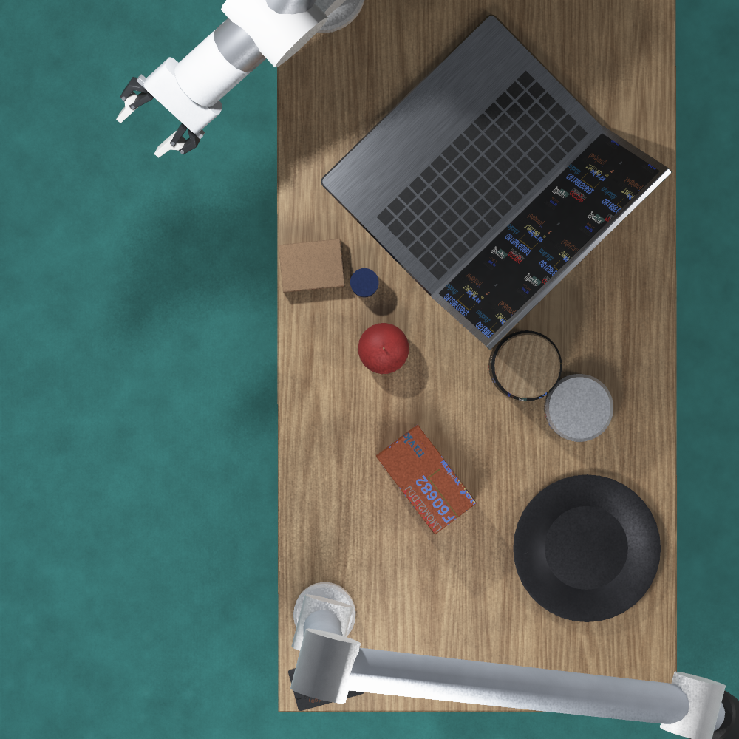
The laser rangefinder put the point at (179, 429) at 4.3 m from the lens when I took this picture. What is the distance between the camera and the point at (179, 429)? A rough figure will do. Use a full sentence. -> The camera depth at the point at (179, 429) is 4.3 m.
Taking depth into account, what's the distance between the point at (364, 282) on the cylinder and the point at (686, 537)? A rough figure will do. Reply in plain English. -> Straight-line distance, the point at (364, 282) on the cylinder to the point at (686, 537): 1.1 m.
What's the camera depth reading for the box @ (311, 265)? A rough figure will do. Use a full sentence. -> Along the camera's viewing axis, the box @ (311, 265) is 3.4 m out.
